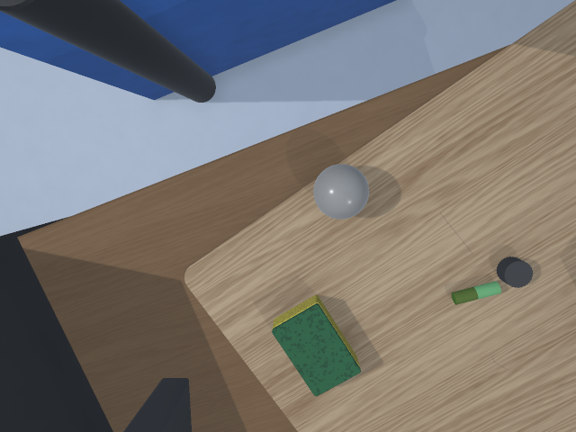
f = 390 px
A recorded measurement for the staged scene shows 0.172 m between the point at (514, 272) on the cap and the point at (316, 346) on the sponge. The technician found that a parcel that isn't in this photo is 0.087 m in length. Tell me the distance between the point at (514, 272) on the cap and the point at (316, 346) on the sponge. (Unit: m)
0.172 m
